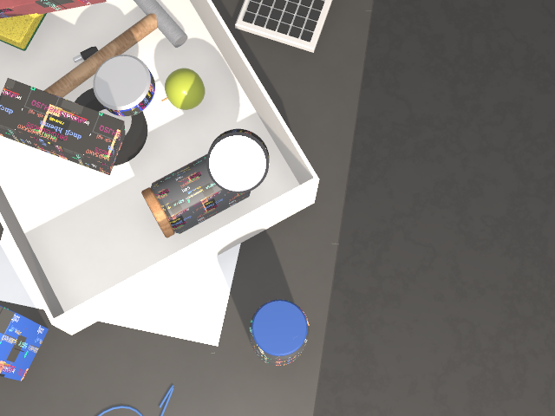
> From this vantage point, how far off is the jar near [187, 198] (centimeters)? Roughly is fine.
119 centimetres.
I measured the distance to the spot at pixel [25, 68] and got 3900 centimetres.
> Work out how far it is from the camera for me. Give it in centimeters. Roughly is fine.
I think there's been a mix-up: it looks like 132 centimetres, not 3900 centimetres.
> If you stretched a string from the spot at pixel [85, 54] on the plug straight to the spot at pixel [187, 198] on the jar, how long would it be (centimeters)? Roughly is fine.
31 centimetres.
